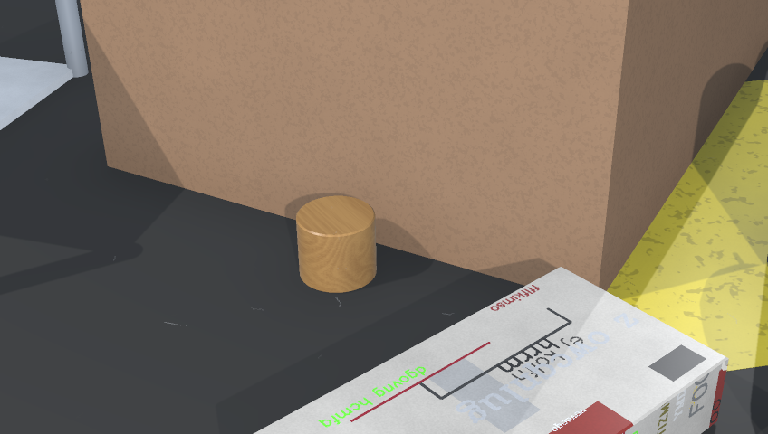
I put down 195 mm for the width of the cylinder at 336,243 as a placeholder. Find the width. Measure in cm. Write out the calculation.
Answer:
Depth ≈ 51.4 cm
Edge pixels: (298, 245), (375, 243)
Span in pixels = √((375 − 298)² + (245 − 243)²) = 77 px
Focal length ≈ 1080 px
Actual span = depth × span in pixels ÷ focal length = 51.4 × 77 ÷ 1080 = 3.7 cm
